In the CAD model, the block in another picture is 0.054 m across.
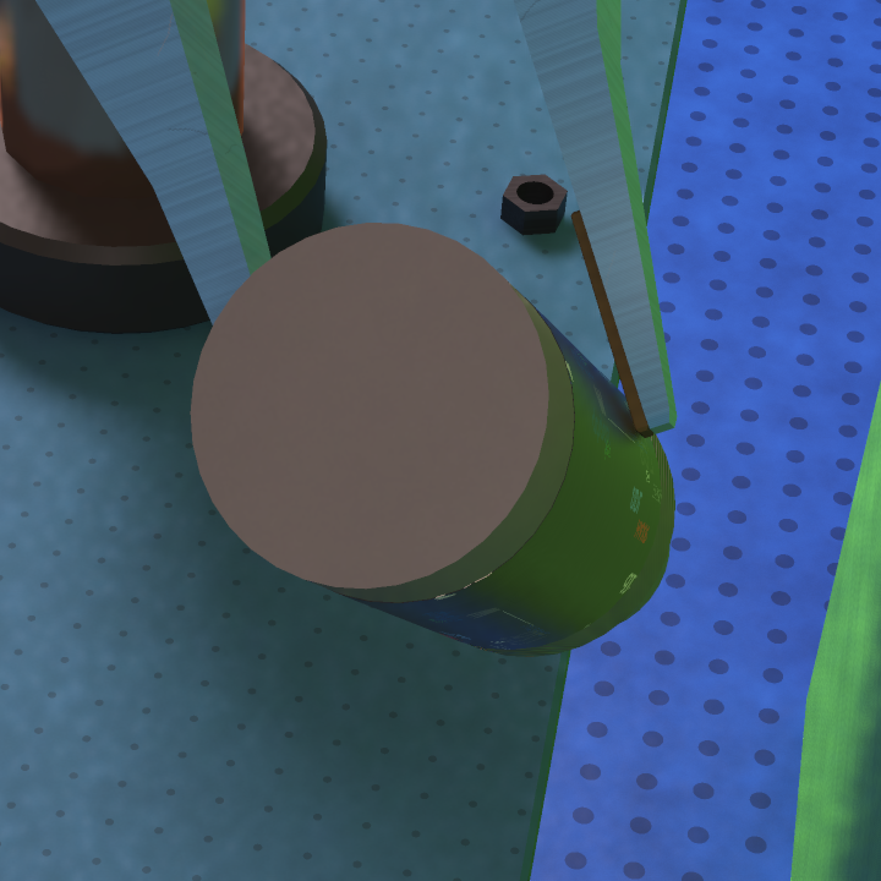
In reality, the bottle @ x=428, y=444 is 0.044 m wide.
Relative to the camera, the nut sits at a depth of 0.894 m.
